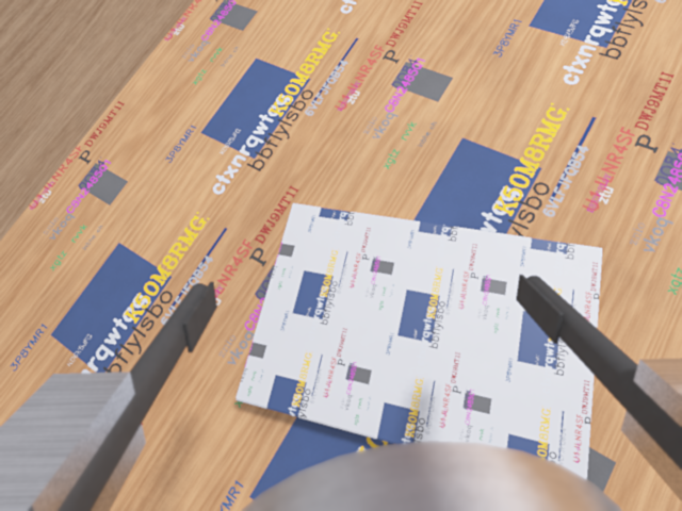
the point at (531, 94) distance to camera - 12 inches
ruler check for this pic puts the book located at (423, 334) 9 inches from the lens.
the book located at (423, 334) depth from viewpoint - 9 inches
